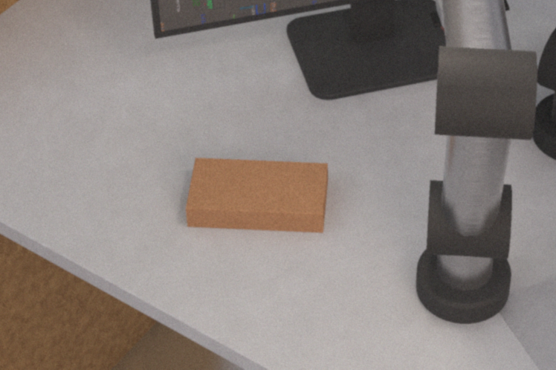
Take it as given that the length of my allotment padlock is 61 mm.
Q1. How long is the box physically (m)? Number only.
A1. 0.16

